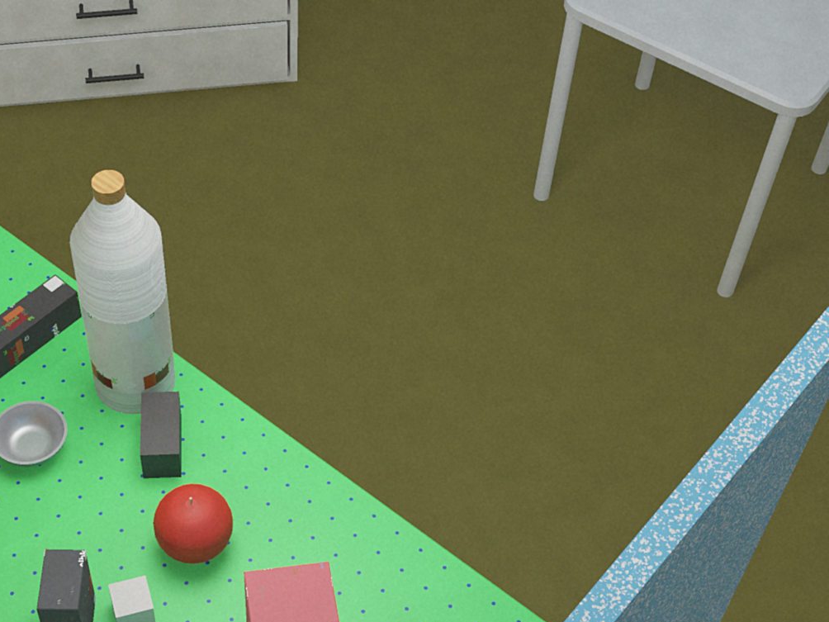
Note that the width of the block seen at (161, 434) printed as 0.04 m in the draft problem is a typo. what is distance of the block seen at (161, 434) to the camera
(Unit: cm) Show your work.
Actual span ≈ 4.1 cm
Endpoints: (140, 435), (181, 435)
Apparent span = 181 - 140 = 41 px
Focal length ≈ 1490 px
Distance = focal length · actual span / apparent span = 1490 · 4.1 / 41 = 149.0 cm
